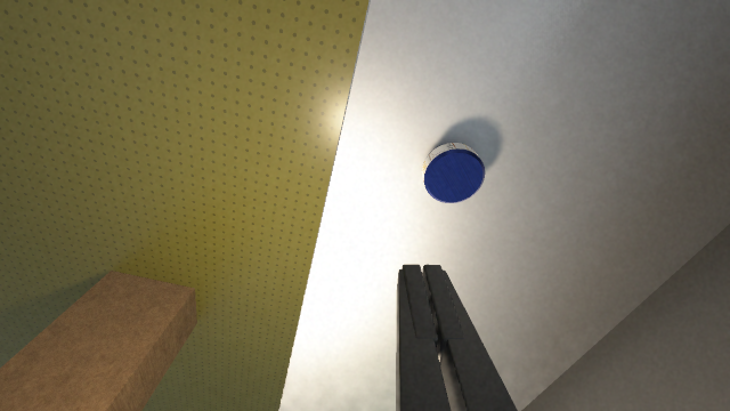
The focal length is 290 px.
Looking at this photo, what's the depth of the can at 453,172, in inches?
Looks like 15.9 inches.
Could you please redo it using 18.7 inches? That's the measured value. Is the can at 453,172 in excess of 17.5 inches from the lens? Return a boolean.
true
